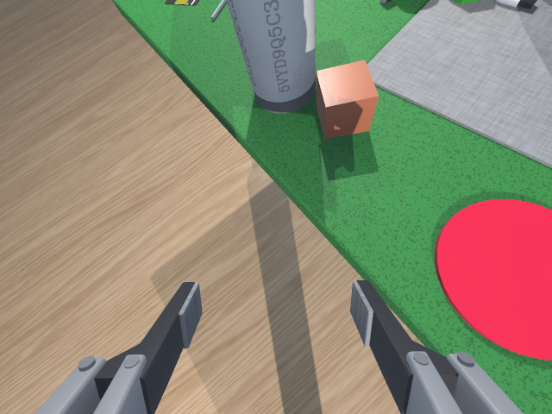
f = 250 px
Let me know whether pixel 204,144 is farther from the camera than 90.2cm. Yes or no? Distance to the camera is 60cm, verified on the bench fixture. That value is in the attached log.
No.
